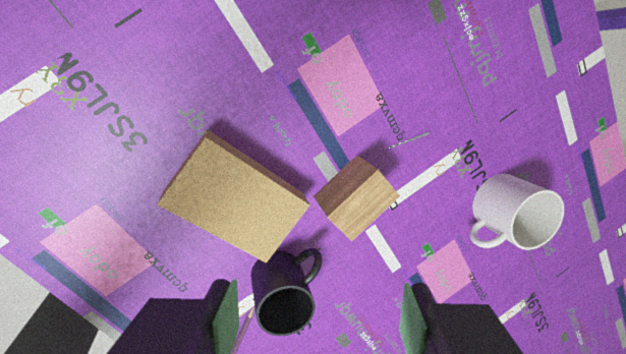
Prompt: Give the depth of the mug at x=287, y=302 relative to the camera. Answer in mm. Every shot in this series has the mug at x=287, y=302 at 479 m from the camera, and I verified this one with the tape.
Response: 479 m can't be right. It looks like about 479 mm.

